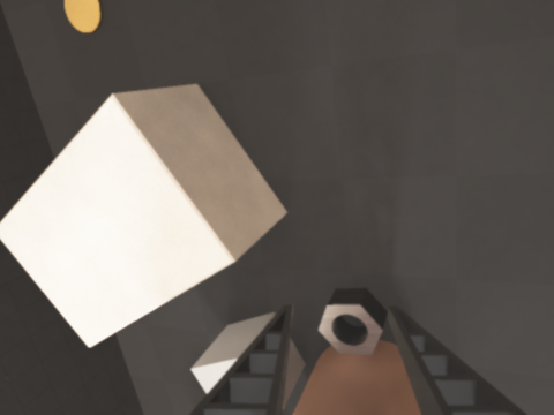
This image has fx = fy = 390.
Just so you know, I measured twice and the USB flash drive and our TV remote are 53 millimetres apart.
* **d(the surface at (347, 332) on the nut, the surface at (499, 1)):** 142 millimetres.
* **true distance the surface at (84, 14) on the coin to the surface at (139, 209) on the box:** 99 millimetres.
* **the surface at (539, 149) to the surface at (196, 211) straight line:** 118 millimetres.
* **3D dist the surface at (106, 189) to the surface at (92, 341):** 81 millimetres.
